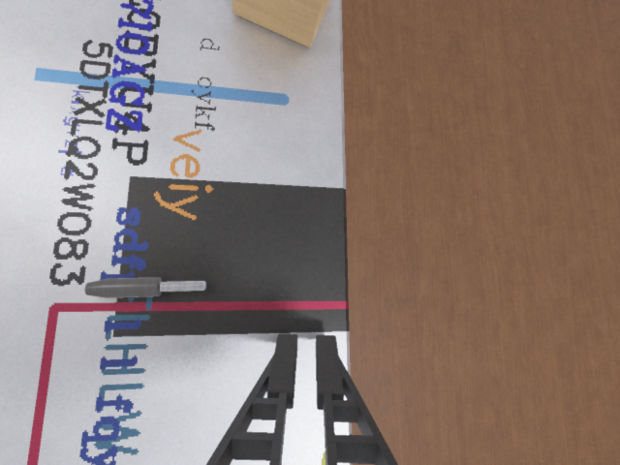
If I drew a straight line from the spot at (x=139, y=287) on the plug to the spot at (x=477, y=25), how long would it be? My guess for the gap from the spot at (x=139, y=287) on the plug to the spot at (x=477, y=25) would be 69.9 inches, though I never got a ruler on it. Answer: 61.1 inches
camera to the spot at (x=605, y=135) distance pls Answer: 49.3 inches
